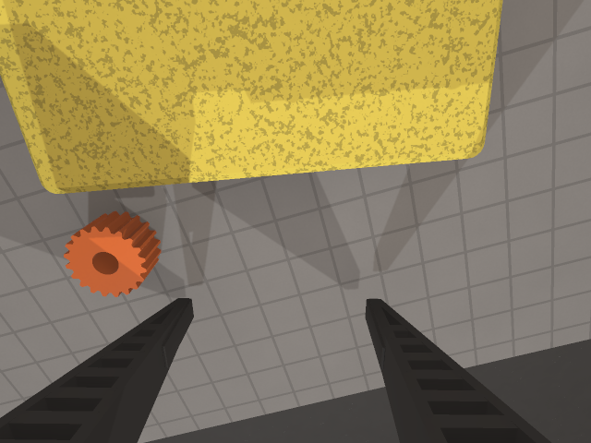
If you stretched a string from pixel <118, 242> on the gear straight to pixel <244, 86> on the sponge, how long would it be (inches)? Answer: 2.9
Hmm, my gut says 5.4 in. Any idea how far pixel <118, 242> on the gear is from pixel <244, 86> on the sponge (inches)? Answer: 2.9
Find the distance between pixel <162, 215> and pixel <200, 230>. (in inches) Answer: 0.6
